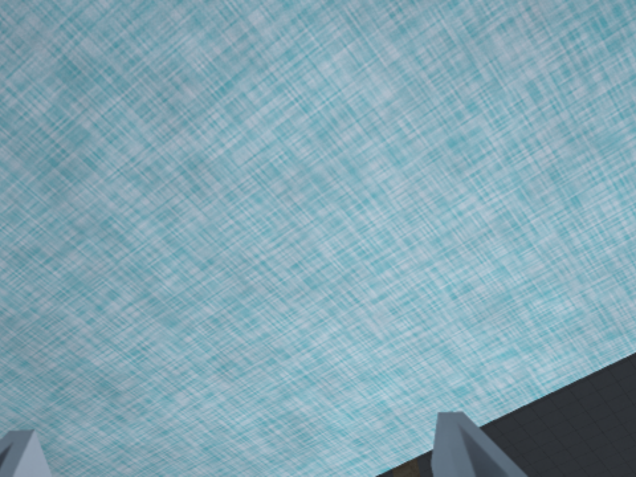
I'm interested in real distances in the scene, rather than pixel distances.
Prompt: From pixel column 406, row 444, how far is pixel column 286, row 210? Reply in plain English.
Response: I get 10.6 inches.

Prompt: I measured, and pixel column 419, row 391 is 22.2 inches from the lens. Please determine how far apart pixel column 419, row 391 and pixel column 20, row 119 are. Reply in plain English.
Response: It comes to 15.2 inches.

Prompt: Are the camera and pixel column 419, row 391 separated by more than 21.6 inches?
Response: yes

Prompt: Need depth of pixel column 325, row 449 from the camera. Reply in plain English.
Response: The camera is 23.7 inches from pixel column 325, row 449.

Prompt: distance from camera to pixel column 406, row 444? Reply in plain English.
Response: Depth: 23.7 inches.

